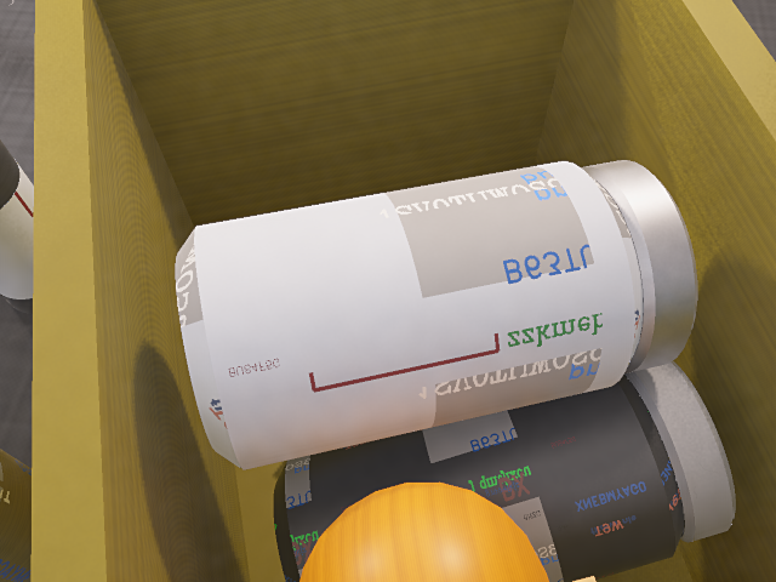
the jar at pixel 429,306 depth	16.9 centimetres
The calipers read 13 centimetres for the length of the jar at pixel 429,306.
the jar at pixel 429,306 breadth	6.4 centimetres
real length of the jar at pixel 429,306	13 centimetres
